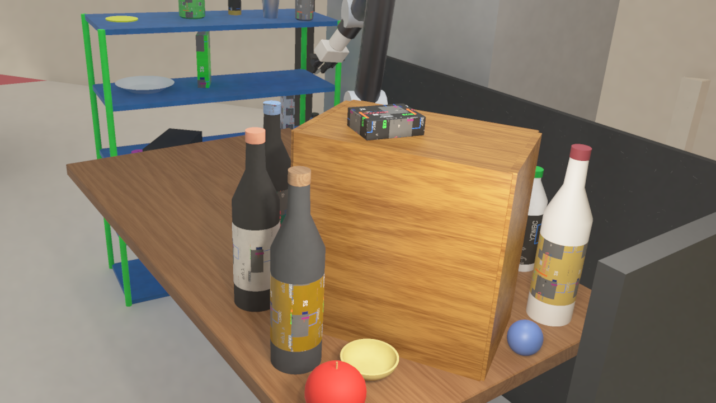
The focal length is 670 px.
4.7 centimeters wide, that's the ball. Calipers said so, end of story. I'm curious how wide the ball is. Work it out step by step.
Actual size = 4.7 cm (given)
Answer: 4.7 cm
